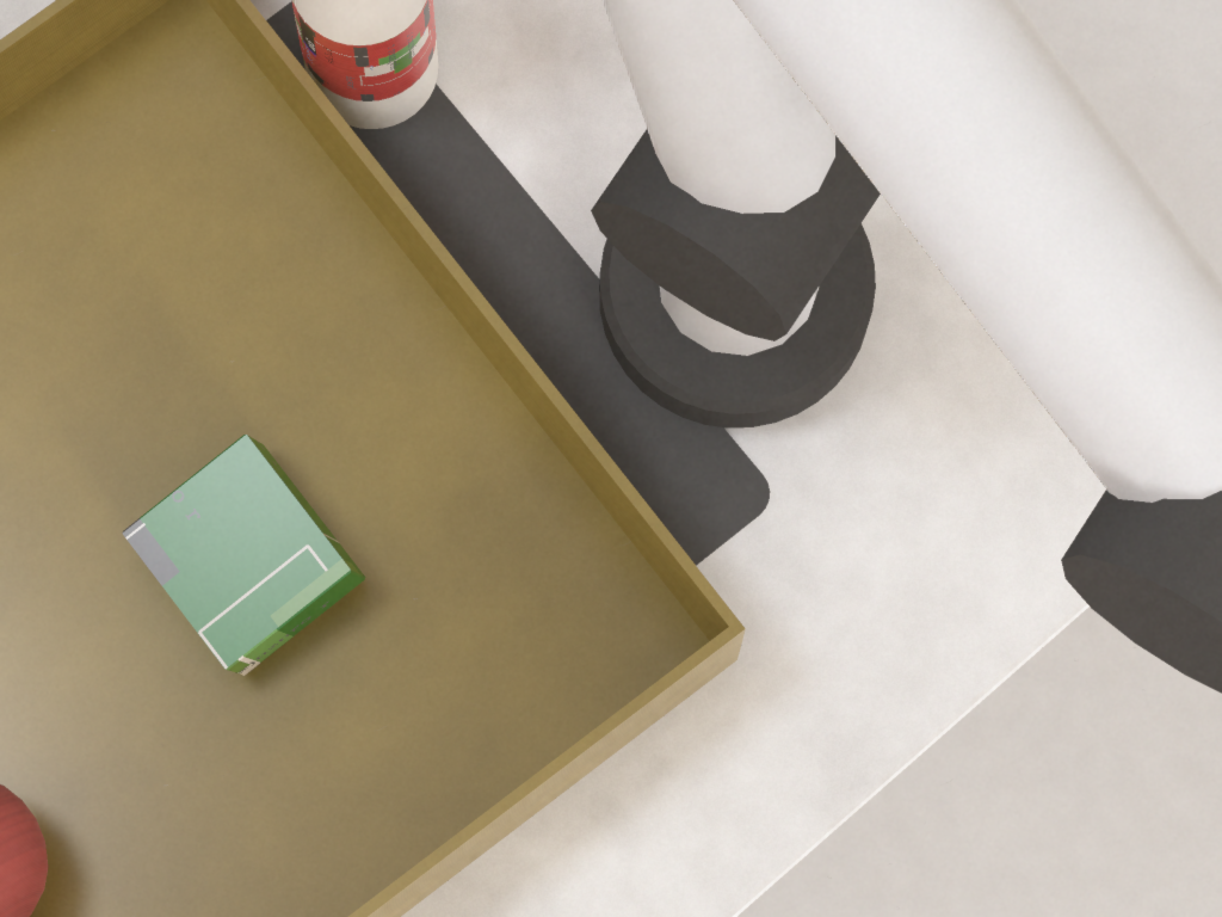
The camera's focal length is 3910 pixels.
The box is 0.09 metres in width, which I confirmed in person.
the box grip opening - 0.09 metres
